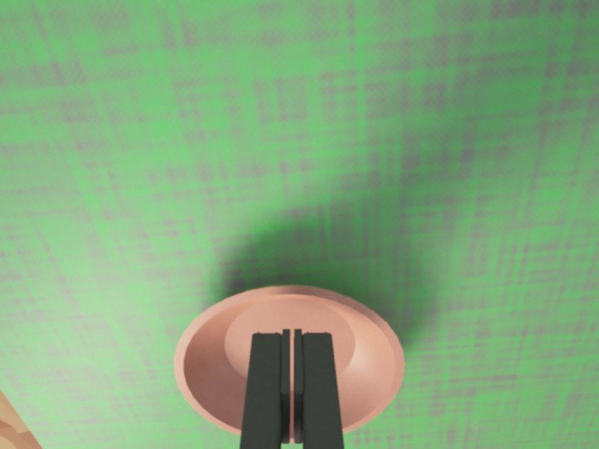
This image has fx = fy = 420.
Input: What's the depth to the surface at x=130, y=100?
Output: 109 millimeters
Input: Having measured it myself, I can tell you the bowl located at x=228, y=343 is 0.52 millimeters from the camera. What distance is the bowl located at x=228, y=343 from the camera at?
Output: That 0.52 millimeters doesn't fit this picture. I'd estimate 149 millimeters.
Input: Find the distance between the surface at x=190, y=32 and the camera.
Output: 101 millimeters
